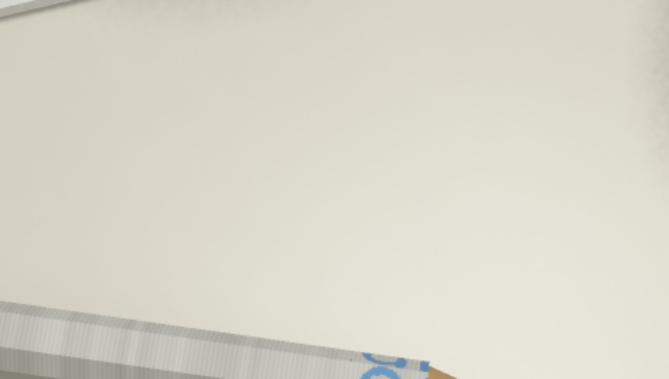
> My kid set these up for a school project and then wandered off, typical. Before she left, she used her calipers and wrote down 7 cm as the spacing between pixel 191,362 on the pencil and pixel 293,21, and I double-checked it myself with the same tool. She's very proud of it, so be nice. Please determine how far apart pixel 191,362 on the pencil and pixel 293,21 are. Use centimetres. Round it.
7 cm
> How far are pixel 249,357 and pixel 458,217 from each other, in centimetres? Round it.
5 cm
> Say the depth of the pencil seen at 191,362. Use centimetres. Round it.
38 cm
